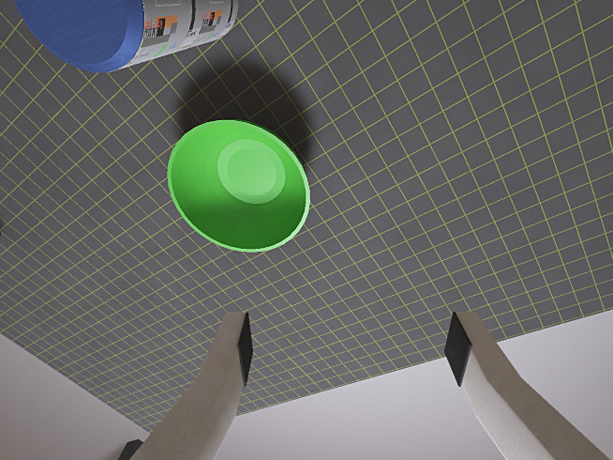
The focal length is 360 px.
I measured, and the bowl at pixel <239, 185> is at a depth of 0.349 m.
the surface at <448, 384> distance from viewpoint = 1.669 m.
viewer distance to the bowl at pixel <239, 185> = 0.349 m.
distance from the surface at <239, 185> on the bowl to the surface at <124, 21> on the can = 0.202 m.
